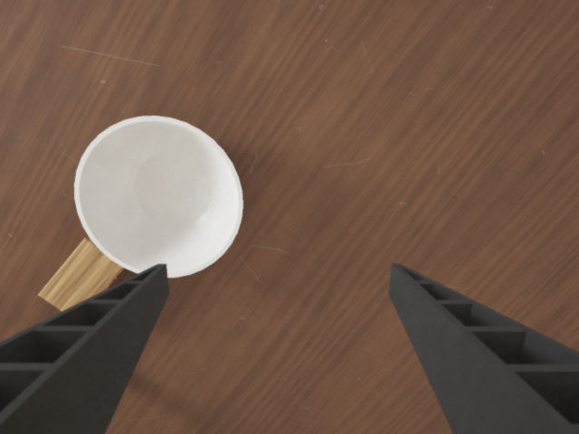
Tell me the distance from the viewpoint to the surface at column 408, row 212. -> The surface at column 408, row 212 sits about 11 in away.
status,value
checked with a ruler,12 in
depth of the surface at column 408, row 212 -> The camera is 12 in from the surface at column 408, row 212.
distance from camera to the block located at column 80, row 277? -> The camera is 11 in from the block located at column 80, row 277.
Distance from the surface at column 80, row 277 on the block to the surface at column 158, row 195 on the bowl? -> I get 3 in.
